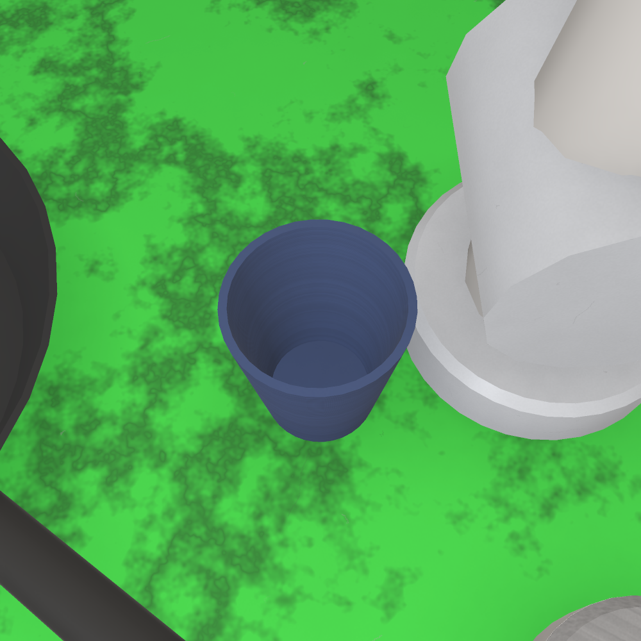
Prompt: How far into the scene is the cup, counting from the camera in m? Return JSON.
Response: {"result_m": 0.323}

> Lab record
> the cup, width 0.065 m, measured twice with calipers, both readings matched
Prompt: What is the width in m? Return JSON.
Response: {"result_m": 0.065}

